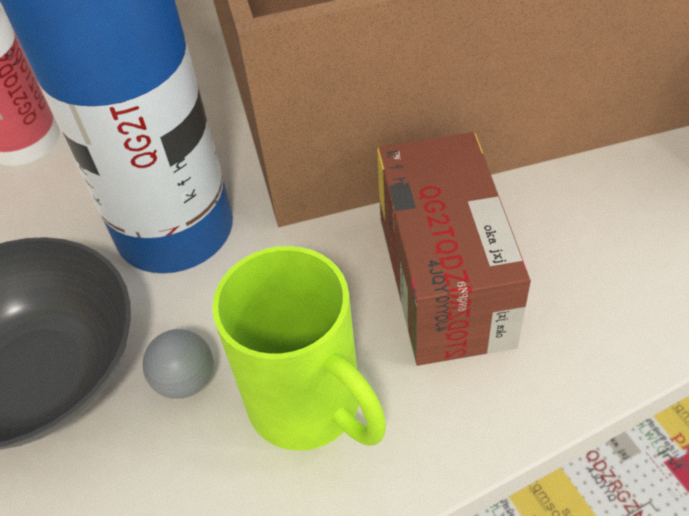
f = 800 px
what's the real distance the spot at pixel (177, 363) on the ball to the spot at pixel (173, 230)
about 10.1 centimetres
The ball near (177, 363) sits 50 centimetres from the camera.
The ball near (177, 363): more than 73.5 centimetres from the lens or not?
no
